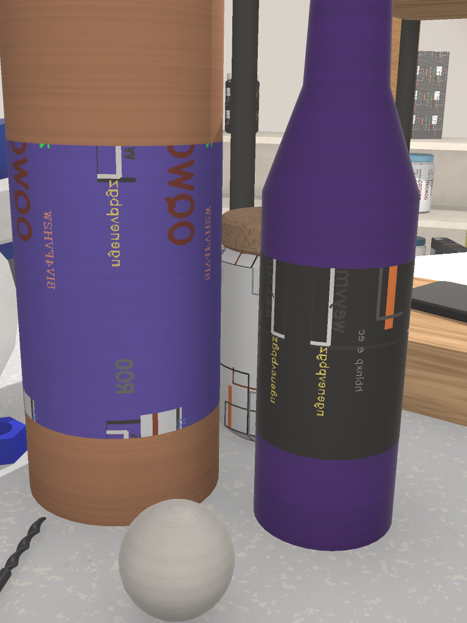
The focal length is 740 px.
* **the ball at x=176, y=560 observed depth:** 23.4 centimetres
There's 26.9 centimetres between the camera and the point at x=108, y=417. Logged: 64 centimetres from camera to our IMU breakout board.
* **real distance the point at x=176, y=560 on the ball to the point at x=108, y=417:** 7 centimetres
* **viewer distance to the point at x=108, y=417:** 26.9 centimetres
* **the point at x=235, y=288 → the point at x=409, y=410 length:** 12.5 centimetres
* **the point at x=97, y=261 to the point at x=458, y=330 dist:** 29.3 centimetres
